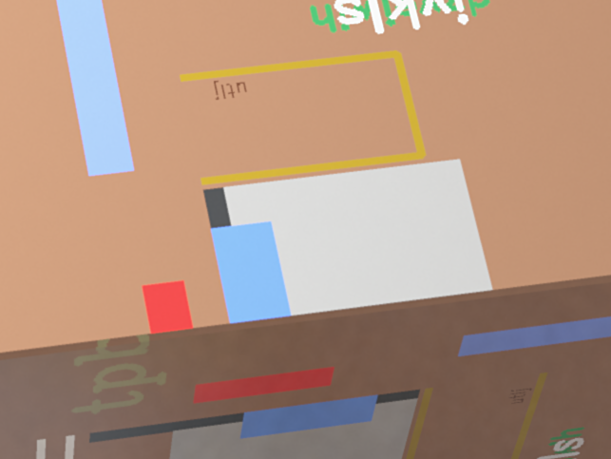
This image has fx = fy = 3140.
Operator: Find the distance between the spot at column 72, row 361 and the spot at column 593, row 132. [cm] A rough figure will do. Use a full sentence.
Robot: The Euclidean distance from the spot at column 72, row 361 to the spot at column 593, row 132 measures 9 cm.
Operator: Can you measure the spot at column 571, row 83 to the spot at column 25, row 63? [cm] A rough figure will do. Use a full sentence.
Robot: As the crow flies, the spot at column 571, row 83 to the spot at column 25, row 63 is 8 cm.
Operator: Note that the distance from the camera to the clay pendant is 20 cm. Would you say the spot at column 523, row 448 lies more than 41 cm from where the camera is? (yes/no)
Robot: Yes
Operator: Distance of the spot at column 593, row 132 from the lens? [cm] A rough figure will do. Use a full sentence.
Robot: The camera sees the spot at column 593, row 132 at a depth of 47 cm.
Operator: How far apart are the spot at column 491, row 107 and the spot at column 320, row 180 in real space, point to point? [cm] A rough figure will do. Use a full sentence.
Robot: The segment joining the spot at column 491, row 107 and the spot at column 320, row 180 has a length of 3 cm.
